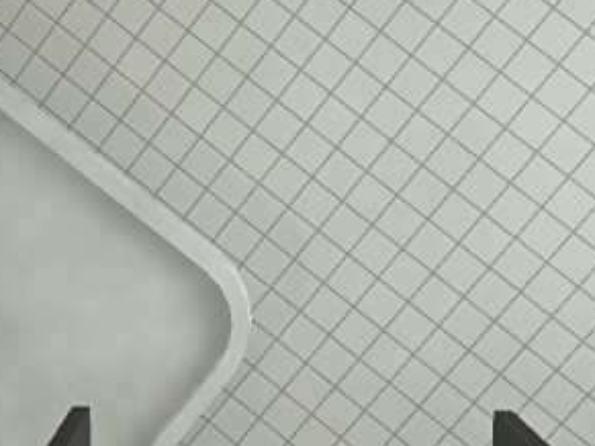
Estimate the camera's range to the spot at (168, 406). It's roughly 26.3 cm from the lens.
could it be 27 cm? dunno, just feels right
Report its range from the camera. 26.3 cm or so.
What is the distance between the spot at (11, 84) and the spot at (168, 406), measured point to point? 16.3 cm
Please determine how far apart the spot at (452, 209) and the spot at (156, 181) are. Around 13 cm, point to point.
